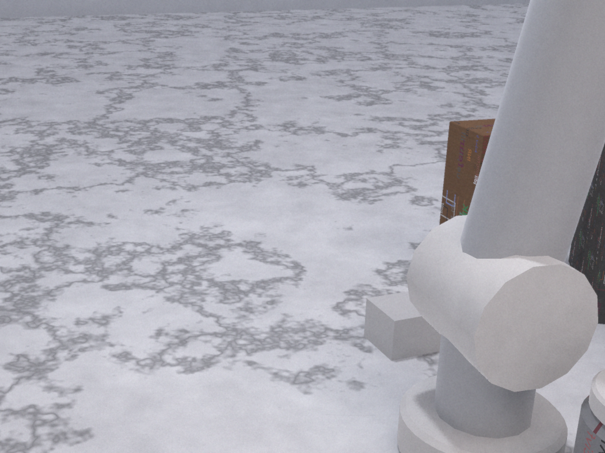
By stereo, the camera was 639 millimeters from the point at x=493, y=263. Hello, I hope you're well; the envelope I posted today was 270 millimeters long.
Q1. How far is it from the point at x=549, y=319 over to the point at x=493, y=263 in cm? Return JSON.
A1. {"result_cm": 5.9}

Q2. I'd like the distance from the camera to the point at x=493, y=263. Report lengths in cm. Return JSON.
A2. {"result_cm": 63.9}

